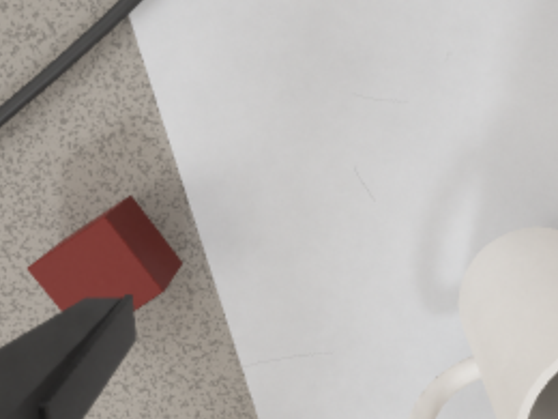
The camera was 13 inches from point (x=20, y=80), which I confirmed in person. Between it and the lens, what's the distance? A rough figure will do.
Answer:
13 inches
